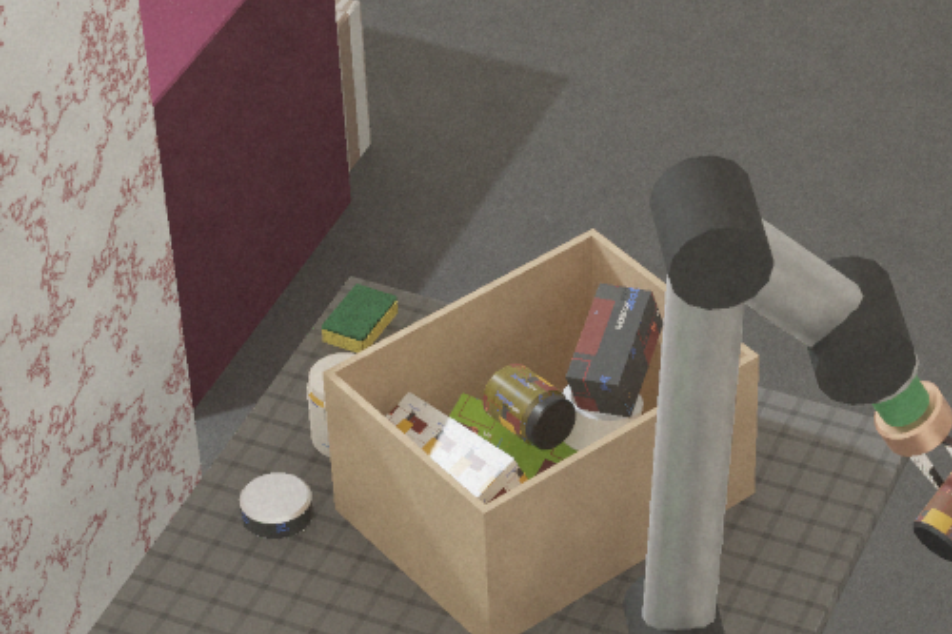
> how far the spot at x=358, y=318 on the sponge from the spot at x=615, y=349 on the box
0.49 meters.
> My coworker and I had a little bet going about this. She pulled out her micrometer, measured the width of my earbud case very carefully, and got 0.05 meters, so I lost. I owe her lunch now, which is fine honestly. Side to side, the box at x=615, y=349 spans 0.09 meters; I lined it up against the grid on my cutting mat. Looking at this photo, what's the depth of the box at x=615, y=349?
3.84 meters.
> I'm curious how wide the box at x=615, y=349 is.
0.09 meters.
